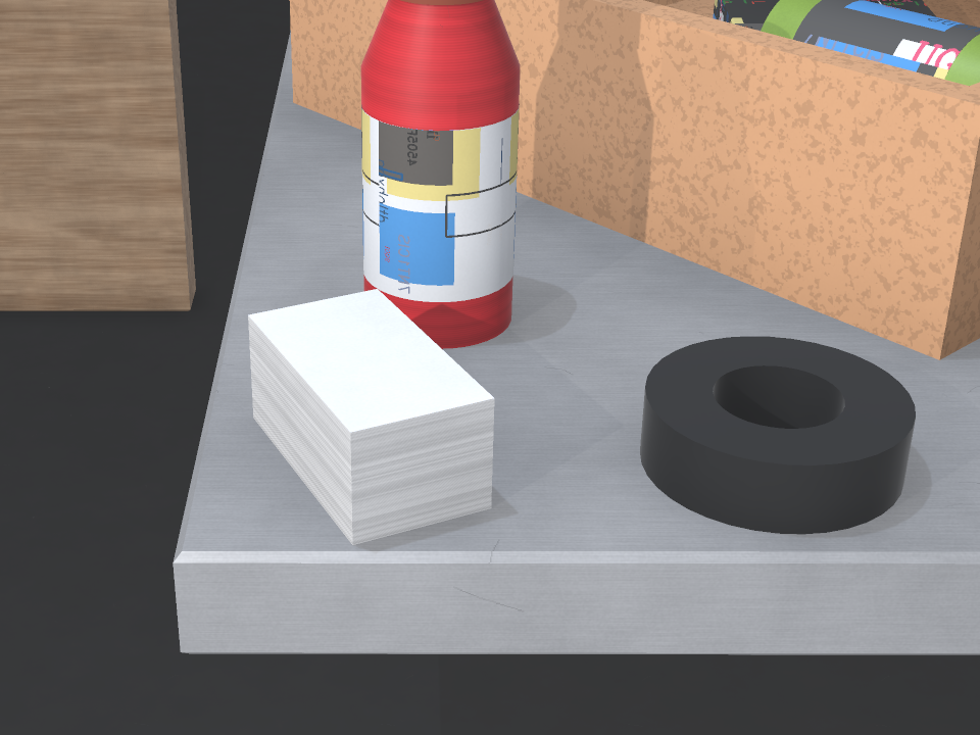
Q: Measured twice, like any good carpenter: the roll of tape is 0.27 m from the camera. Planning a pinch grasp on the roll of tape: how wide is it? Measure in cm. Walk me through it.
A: Distance: about 27.0 cm (given)
Endpoints: (642, 418), (908, 451)
Span in pixels = sqrt((908 - 642)^2 + (451 - 418)^2) = 268 px
Focal length: about 1590 px
True span = distance * span in pixels / focal length = 27.0 * 268 / 1590 = 4.6 cm
